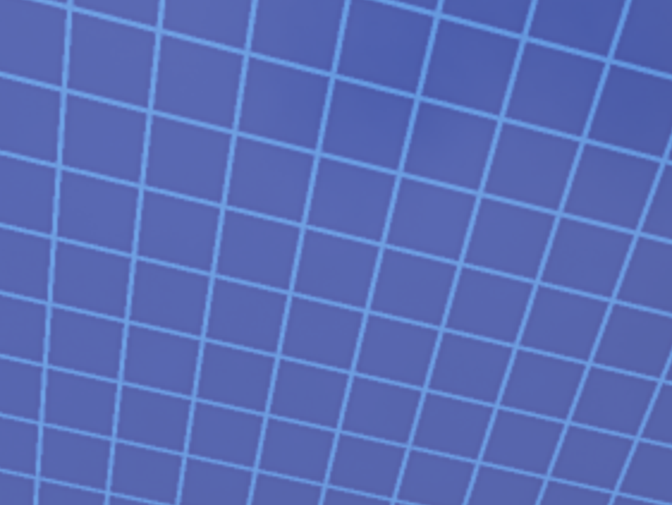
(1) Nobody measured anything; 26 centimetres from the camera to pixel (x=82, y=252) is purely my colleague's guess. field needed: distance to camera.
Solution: It's roughly 21.7 centimetres from the lens.
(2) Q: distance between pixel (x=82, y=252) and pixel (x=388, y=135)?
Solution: It comes to 7 centimetres.
